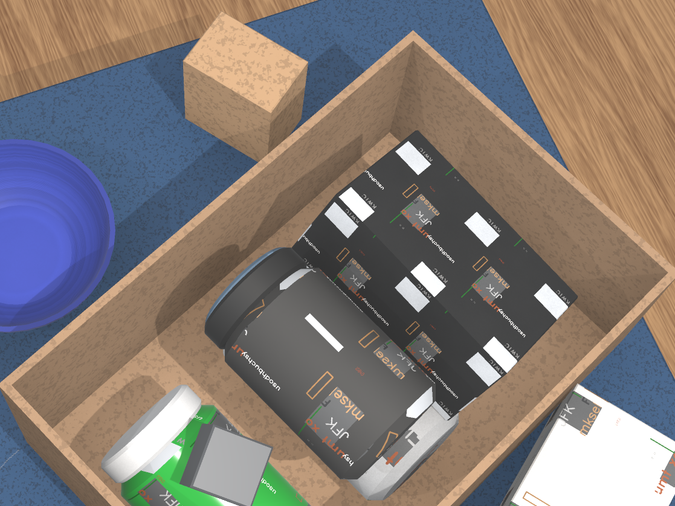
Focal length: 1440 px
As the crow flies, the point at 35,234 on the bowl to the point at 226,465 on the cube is 235mm.
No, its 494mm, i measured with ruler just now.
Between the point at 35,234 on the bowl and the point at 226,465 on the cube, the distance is 494mm.
